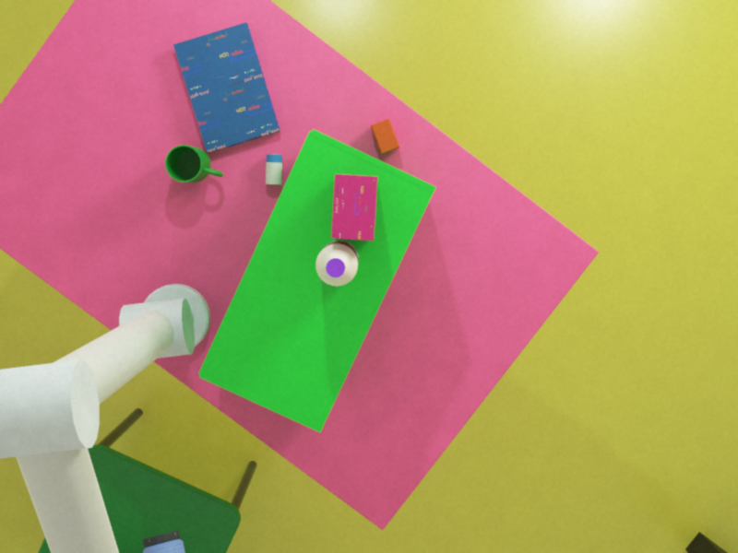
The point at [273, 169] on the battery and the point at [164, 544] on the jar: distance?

Approximately 0.76 m.

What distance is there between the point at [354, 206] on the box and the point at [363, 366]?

Approximately 0.59 m.

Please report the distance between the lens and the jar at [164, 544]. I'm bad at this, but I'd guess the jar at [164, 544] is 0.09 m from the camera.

Approximately 1.68 m.

